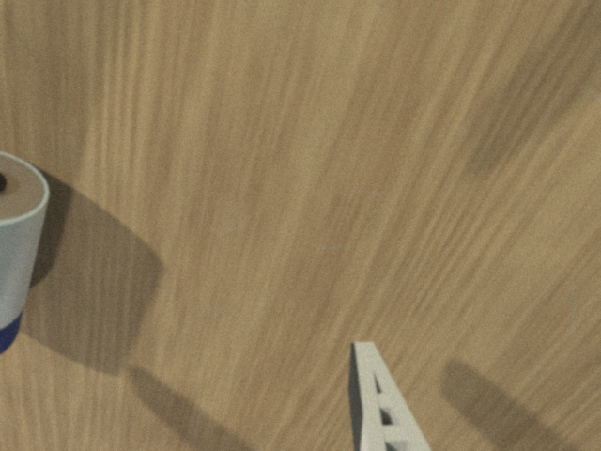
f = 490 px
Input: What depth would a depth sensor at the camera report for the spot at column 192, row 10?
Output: 9.6 cm.
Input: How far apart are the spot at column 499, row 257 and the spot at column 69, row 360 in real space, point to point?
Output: 13.6 cm.
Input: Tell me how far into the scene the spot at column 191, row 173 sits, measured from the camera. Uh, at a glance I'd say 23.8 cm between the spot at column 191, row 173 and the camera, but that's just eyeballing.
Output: 11.7 cm.
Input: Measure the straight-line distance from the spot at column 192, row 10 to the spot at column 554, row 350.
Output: 14.5 cm.
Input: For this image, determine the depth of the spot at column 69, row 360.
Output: 15.9 cm.
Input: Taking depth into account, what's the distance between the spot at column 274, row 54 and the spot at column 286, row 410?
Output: 12.6 cm.
